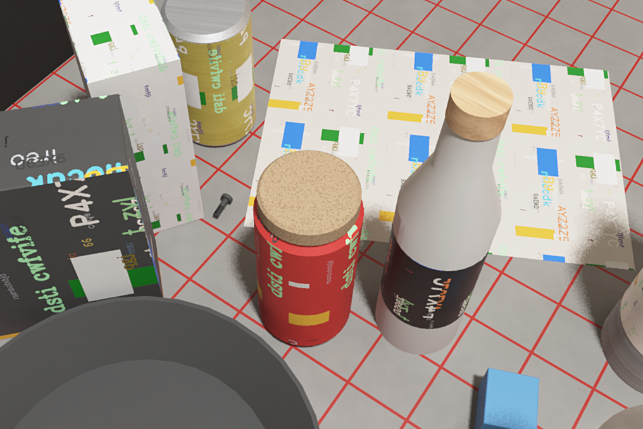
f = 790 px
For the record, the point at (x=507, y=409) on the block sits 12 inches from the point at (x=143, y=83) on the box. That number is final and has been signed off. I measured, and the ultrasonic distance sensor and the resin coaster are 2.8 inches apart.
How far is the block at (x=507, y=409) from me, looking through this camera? approx. 19.9 inches
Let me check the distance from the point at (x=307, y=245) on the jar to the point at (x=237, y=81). approx. 8 inches
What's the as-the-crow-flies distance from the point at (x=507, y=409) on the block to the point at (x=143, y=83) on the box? 12 inches
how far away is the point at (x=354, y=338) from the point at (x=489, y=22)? approx. 14.1 inches
